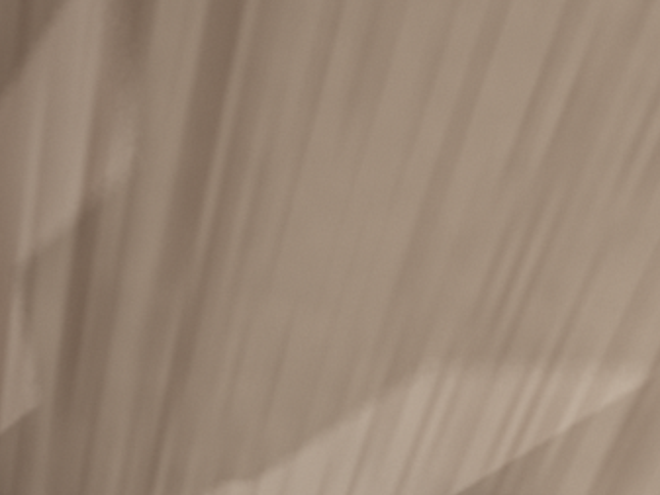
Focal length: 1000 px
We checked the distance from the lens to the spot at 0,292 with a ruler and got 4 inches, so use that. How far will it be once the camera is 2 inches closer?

2 inches.

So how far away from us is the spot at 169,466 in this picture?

About 4.4 inches.

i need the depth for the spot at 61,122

About 3.7 inches.

